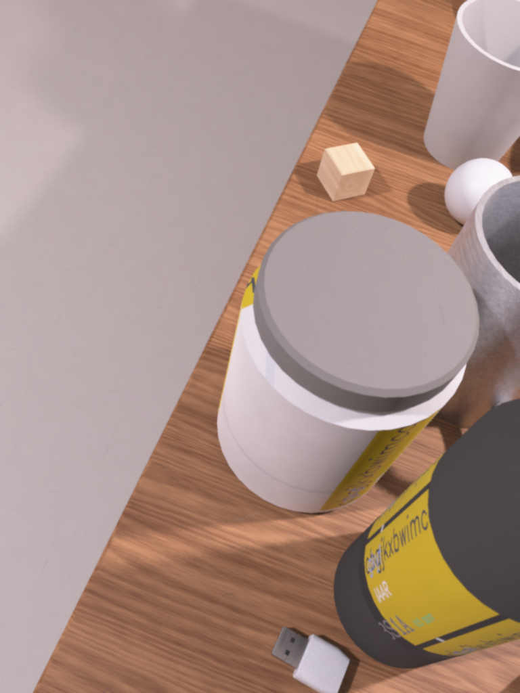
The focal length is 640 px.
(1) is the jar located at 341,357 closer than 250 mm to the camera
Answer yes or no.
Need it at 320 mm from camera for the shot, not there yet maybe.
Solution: yes
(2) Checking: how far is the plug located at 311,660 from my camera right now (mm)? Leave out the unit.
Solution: 263
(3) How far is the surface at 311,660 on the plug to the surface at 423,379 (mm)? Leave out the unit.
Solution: 133
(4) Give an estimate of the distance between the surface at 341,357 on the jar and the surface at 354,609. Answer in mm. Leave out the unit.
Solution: 116
